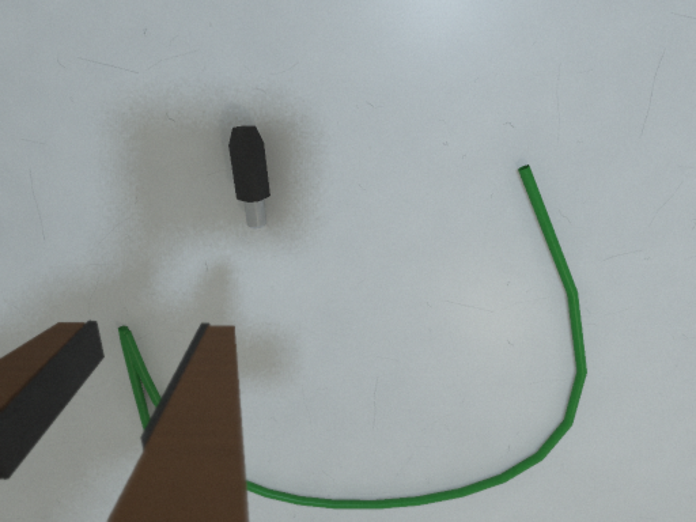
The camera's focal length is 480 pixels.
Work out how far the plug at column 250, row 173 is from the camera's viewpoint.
20.4 centimetres

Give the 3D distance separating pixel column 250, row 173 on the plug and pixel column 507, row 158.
11.2 centimetres

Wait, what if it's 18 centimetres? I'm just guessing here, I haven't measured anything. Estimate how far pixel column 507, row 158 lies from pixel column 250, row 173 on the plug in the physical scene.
11.2 centimetres

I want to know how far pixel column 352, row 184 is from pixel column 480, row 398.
13.7 centimetres

